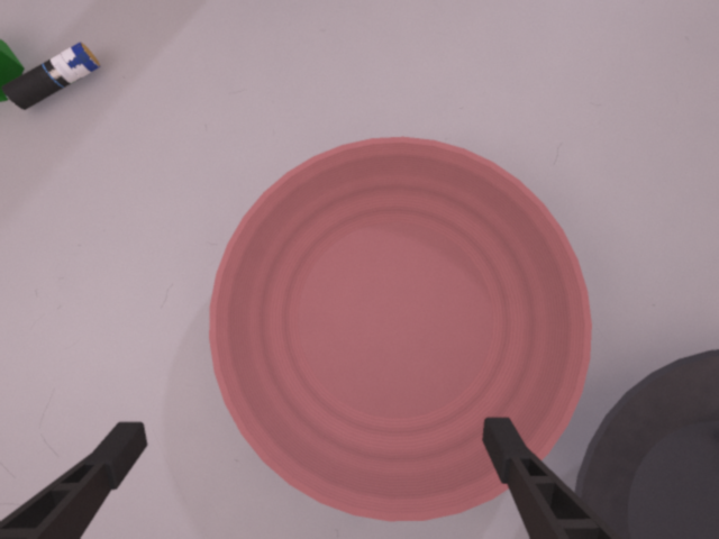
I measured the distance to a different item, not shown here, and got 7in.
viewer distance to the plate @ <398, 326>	8in
